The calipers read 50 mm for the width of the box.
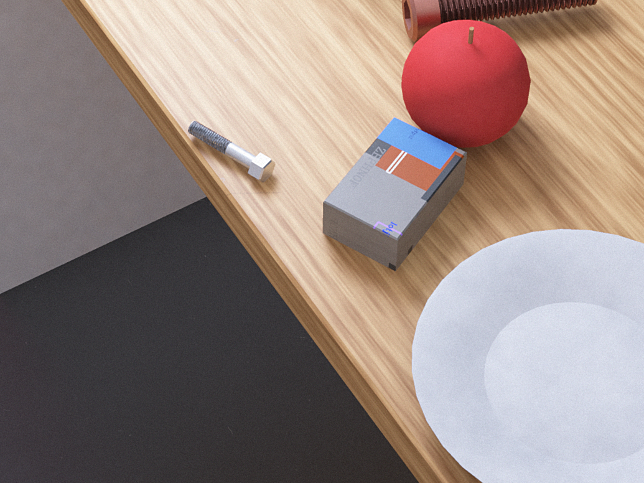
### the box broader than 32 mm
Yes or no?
yes

